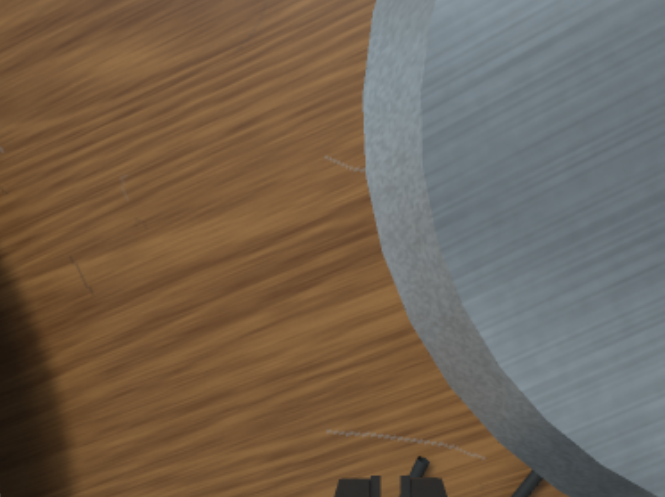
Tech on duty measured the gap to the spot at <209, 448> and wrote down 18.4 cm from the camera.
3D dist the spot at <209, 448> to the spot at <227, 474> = 0.8 cm.
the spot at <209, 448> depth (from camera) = 18.4 cm.
